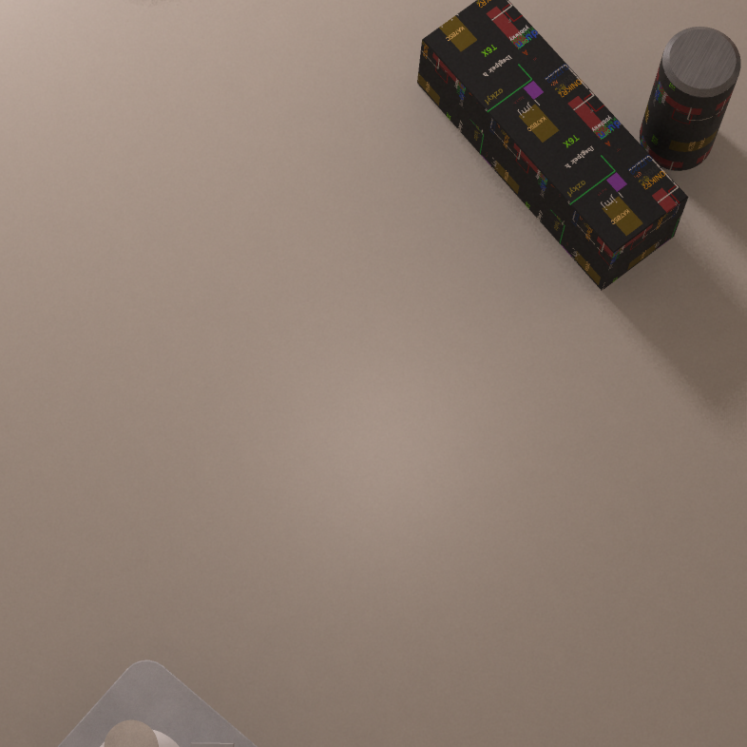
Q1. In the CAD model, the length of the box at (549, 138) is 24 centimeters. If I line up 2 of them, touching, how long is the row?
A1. That would be 48 centimeters.

